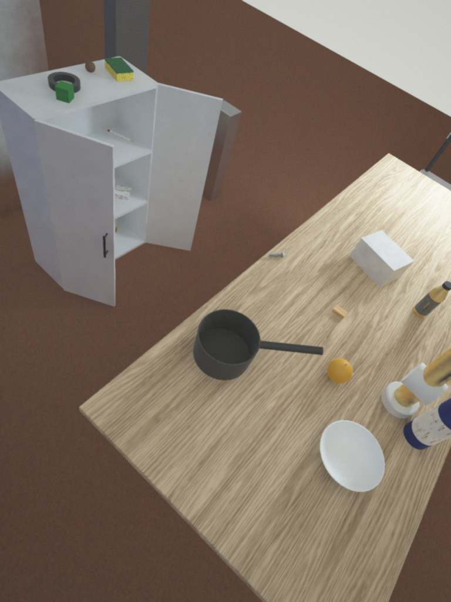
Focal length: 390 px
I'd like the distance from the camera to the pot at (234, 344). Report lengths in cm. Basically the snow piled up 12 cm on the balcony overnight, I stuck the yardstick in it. 112.3
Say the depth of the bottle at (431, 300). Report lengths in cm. 128.9
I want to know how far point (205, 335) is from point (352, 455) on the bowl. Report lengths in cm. 49.9
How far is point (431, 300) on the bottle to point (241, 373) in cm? 70.7
